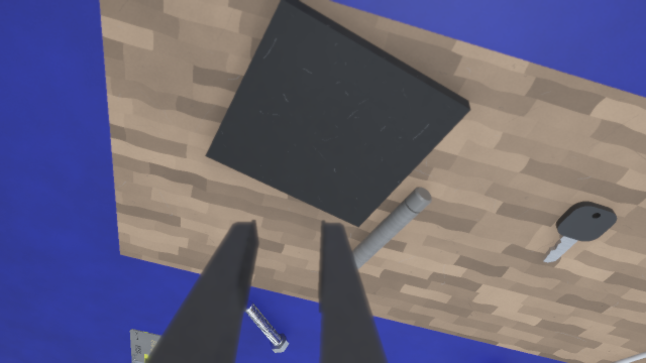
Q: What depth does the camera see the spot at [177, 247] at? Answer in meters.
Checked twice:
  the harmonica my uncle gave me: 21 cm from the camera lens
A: ~0.285 m.
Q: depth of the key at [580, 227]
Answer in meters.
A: ~0.231 m.
